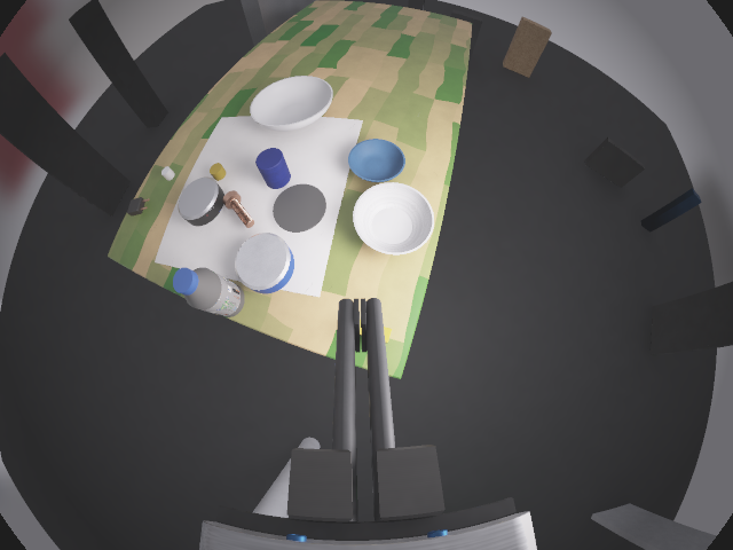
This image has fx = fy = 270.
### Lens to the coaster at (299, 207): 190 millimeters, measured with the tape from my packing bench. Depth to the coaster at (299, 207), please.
190 millimeters

